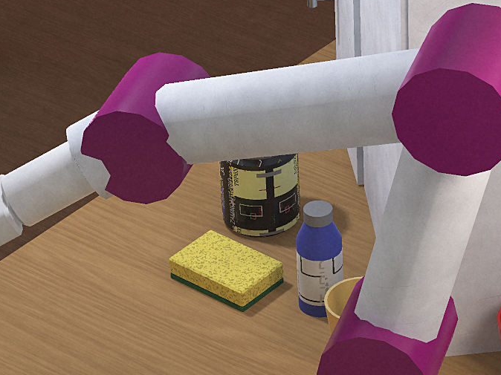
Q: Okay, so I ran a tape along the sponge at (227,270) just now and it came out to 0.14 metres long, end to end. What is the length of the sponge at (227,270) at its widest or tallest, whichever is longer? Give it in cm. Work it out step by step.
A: True size = 14.0 cm, as given
There's nothing to calculate: the length is 14.0 cm.
